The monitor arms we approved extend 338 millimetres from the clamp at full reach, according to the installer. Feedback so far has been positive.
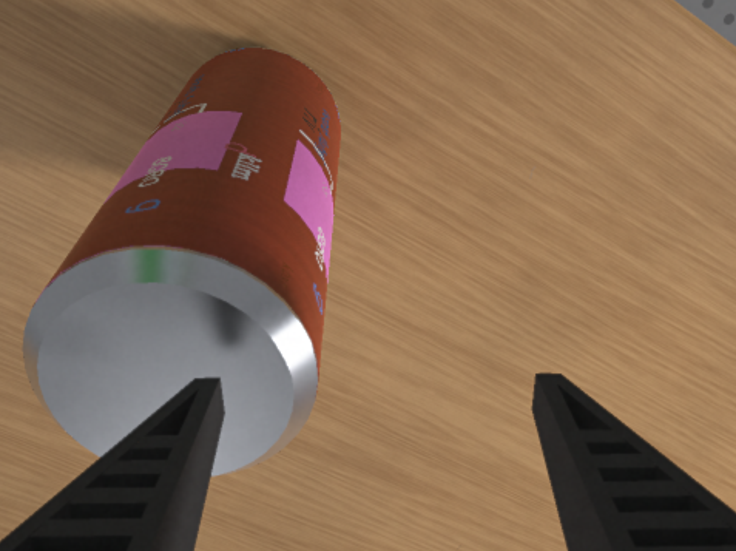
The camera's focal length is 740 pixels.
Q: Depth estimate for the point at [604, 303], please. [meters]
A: 0.283 metres
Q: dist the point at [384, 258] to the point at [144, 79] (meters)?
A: 0.102 metres
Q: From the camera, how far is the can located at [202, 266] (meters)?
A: 0.122 metres
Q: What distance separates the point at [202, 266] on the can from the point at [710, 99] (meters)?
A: 0.191 metres
